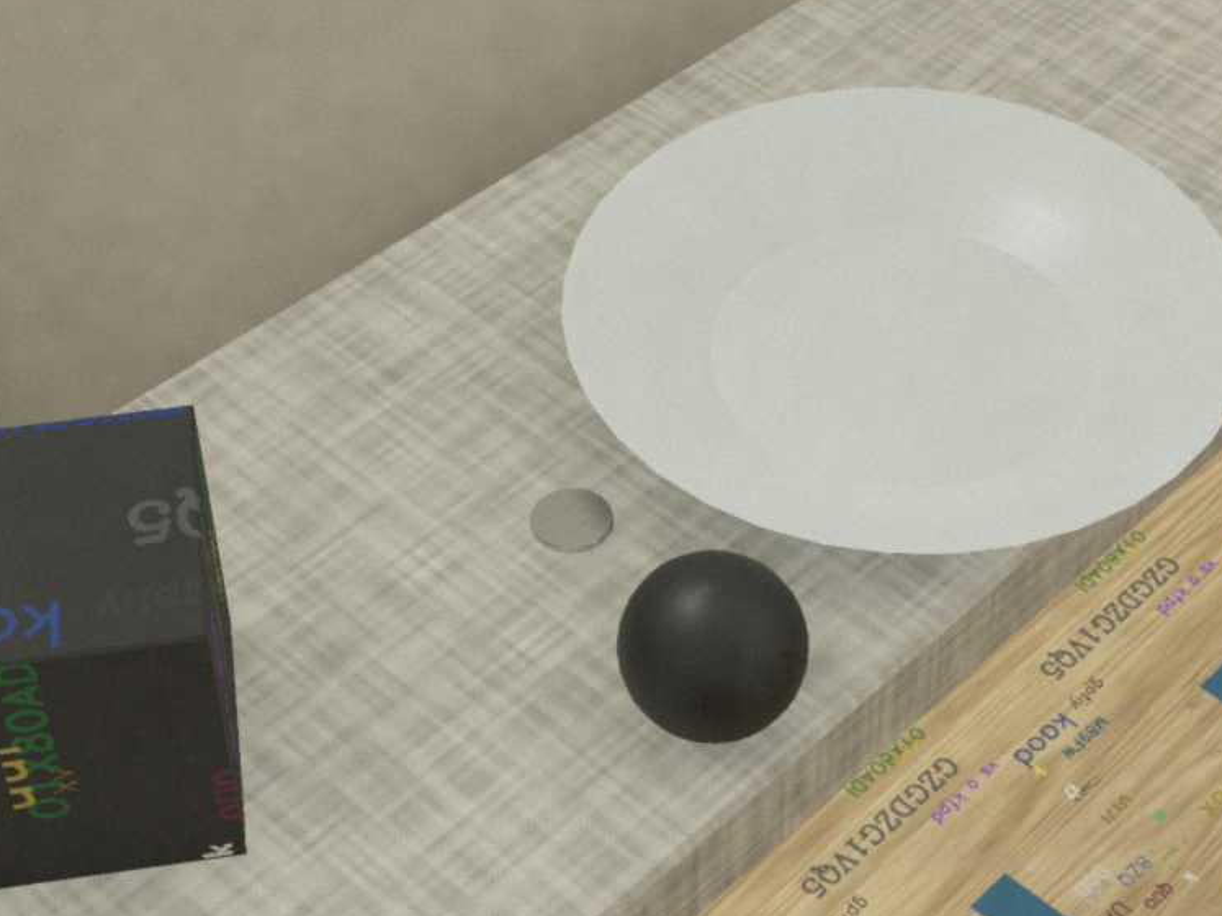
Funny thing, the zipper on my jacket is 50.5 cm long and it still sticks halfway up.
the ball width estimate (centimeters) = 4.2
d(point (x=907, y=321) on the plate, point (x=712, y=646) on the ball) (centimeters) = 15.1
